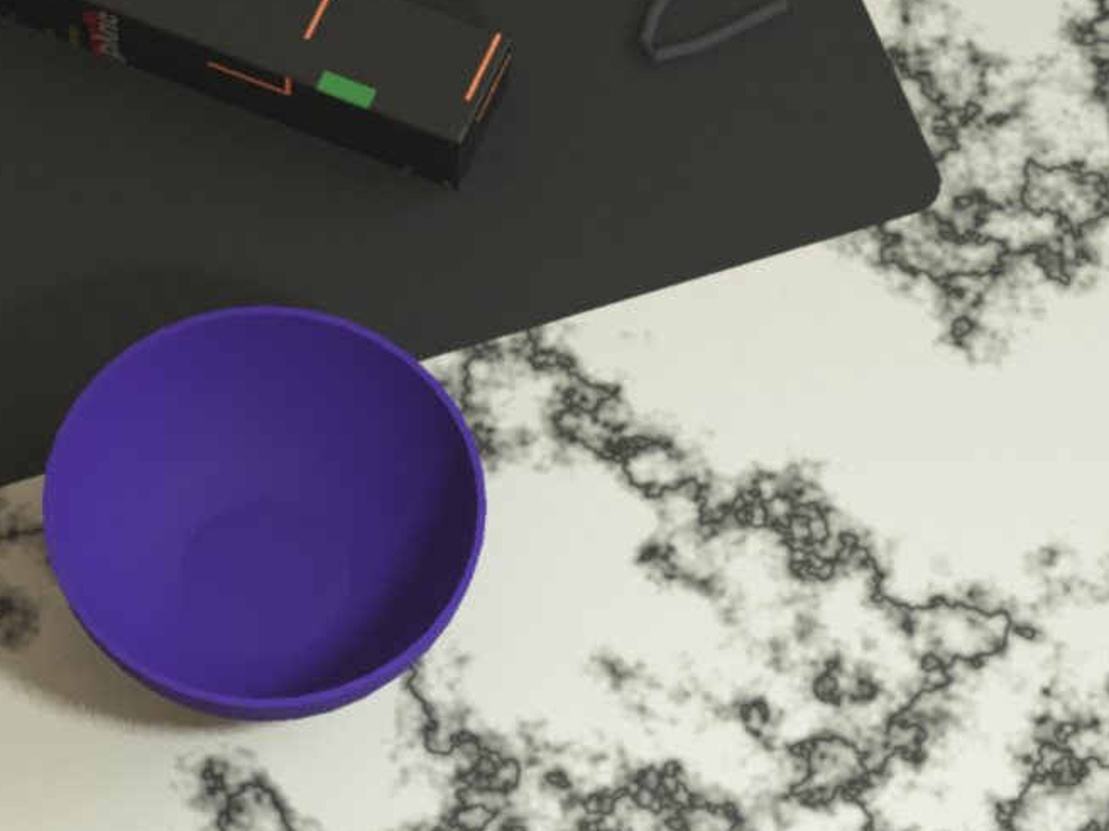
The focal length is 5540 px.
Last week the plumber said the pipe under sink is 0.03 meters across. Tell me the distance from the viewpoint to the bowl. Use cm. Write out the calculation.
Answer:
Real span ~ 15.6 cm
Edge pixels: (112, 661), (414, 360)
Span in the image = sqrt((414 - 112)**2 + (661 - 360)**2) = 426 px
Distance from the camera = focal length * real span / span in the image = 5540 * 15.6 / 426 = 202.9 cm
